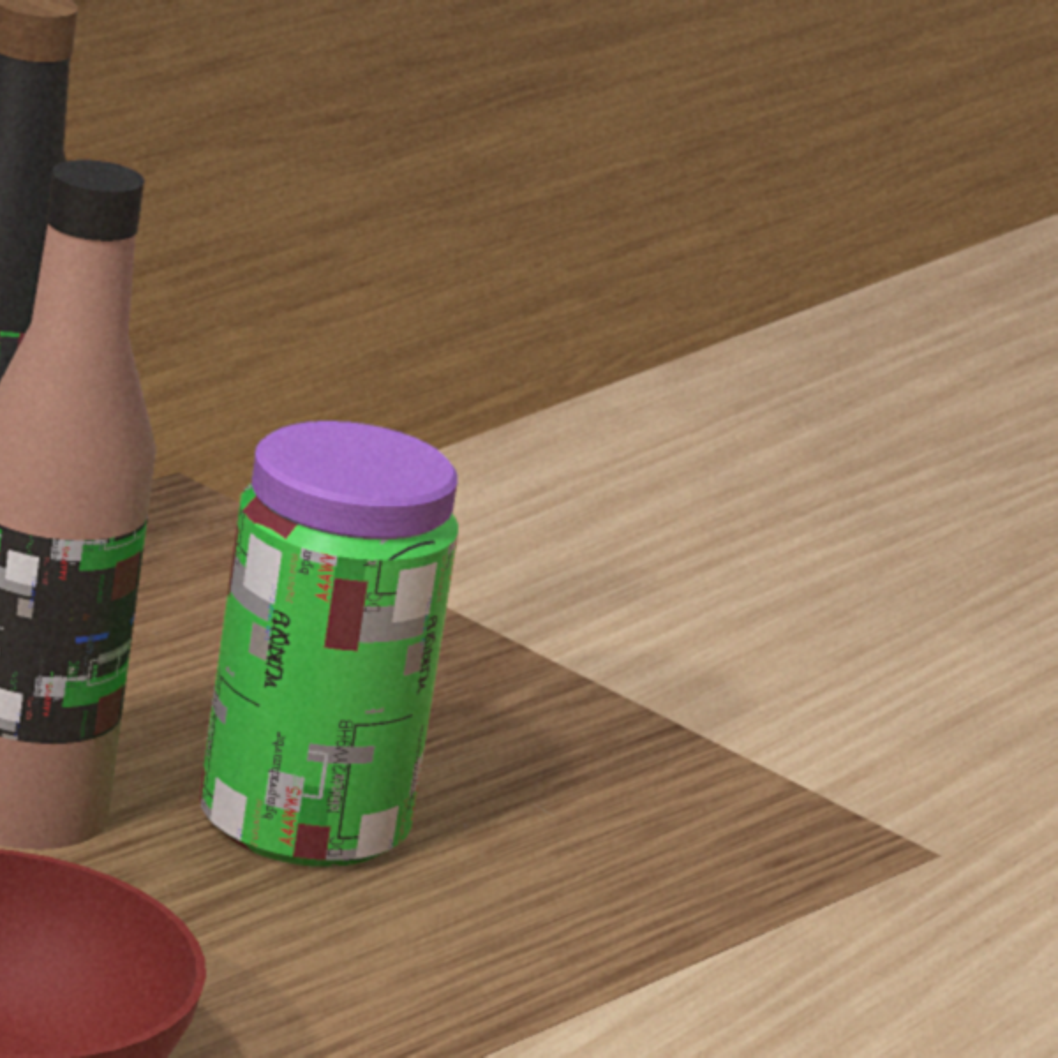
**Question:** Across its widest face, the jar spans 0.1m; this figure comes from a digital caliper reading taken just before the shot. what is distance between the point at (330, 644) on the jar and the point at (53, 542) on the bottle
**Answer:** About 0.13m

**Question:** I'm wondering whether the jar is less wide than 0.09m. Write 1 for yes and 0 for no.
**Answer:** 0

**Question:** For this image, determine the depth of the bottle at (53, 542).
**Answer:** About 1.95m

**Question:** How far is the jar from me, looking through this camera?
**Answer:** About 1.98m

